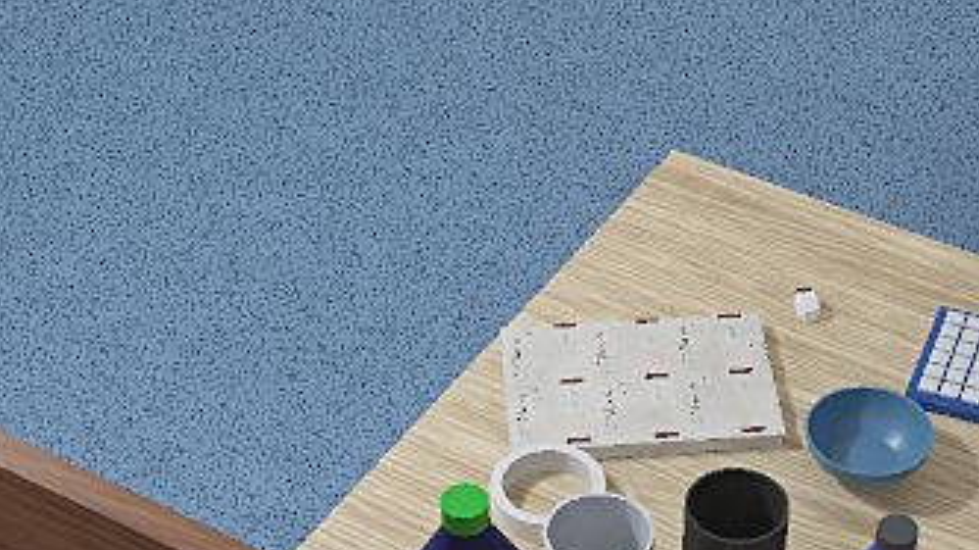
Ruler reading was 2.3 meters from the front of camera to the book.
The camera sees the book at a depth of 2.3 meters.
